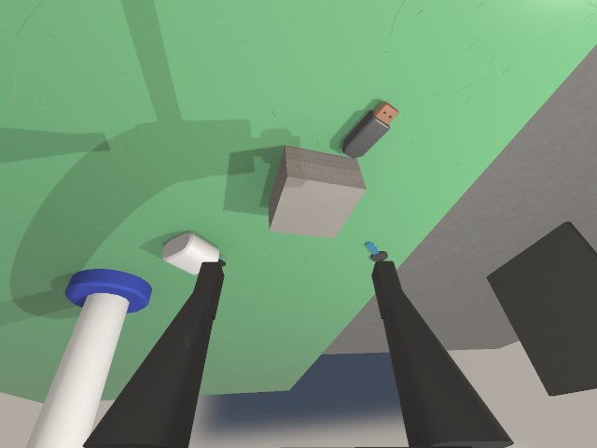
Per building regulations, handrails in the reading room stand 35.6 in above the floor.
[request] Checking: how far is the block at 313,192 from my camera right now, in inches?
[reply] I'd estimate 8.1 in.
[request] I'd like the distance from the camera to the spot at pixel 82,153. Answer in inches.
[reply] 8.1 in from the camera.
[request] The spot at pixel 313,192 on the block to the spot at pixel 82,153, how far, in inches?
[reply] Estimated: 6.7 in.
